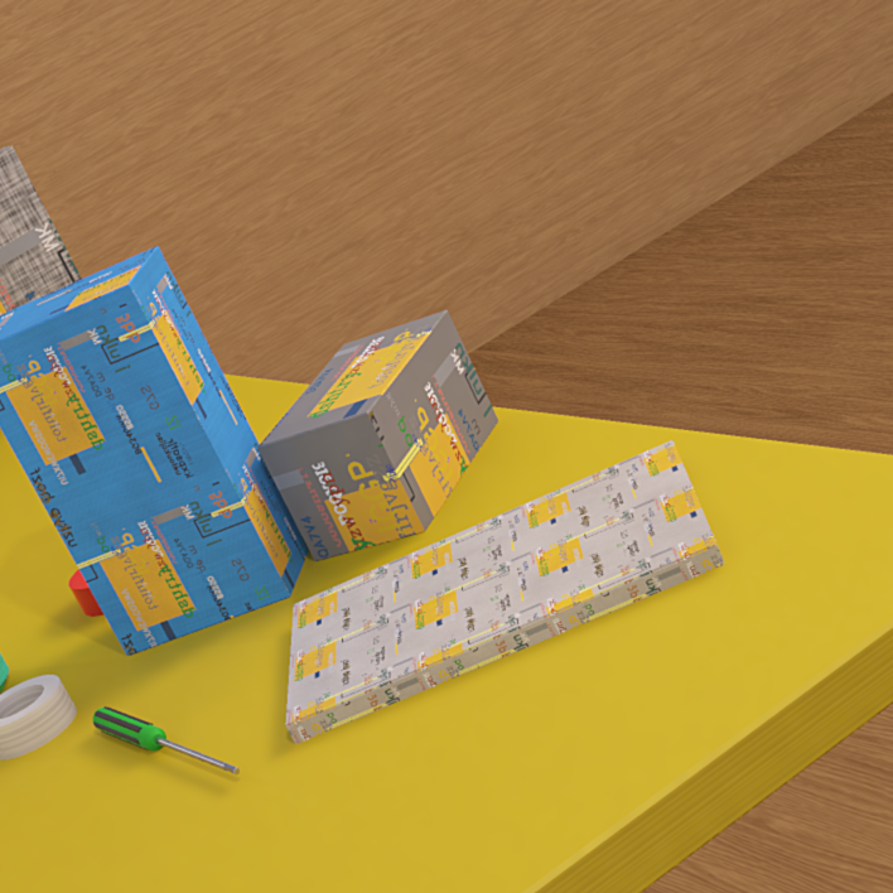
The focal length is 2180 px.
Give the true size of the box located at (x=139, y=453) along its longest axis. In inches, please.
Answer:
About 7.6 in.
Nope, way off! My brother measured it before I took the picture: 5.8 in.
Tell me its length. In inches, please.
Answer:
Based on your figure, 5.8 in.
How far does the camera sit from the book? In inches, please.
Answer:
That's 30 in.
